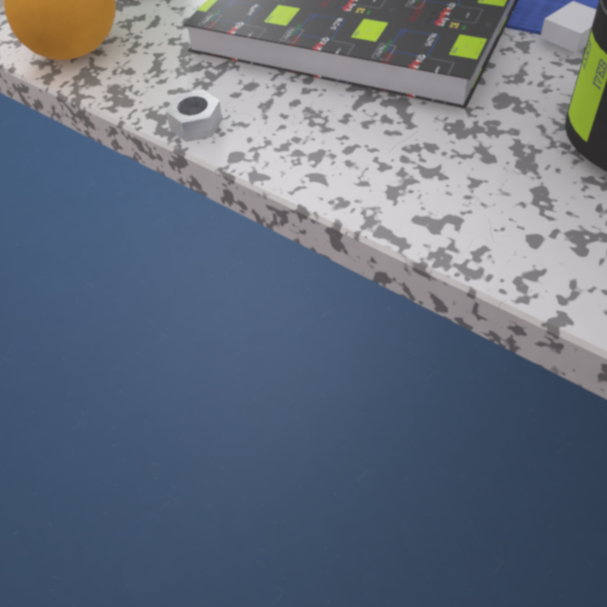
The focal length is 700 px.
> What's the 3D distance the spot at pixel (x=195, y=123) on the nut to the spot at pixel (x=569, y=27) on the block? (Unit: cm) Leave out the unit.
21
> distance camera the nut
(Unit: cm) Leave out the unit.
37.1
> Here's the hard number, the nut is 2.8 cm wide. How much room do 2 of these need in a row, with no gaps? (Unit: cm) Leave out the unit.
5.6
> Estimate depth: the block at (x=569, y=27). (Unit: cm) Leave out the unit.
38
